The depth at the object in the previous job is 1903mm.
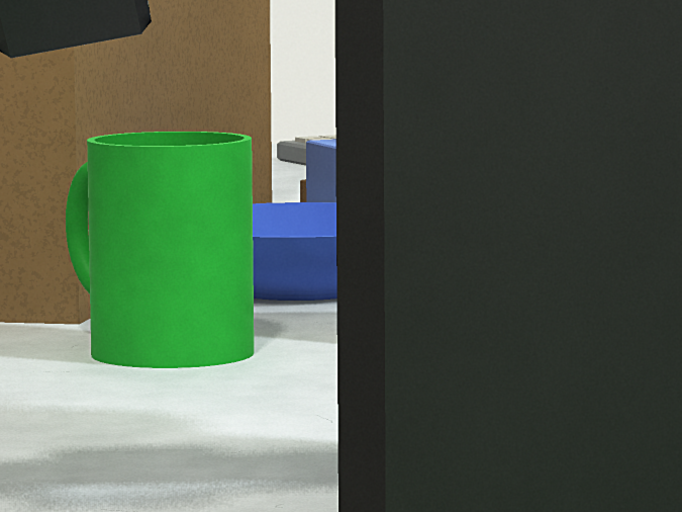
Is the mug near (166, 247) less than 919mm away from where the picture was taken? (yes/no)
No.
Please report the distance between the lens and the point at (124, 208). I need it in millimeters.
Approximately 1149mm.
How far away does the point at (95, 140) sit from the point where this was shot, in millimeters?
Approximately 1178mm.
